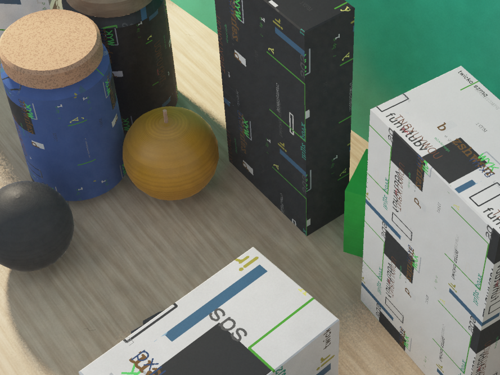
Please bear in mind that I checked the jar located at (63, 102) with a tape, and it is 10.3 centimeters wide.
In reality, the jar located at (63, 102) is 10.3 centimeters wide.
